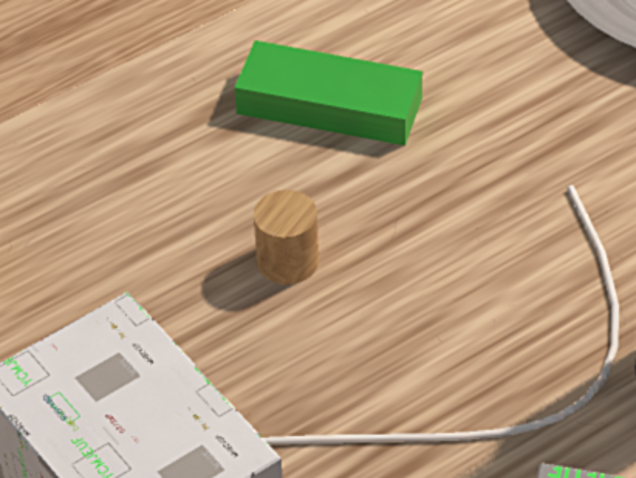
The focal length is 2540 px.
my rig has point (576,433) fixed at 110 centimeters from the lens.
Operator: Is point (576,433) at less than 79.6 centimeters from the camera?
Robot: No.
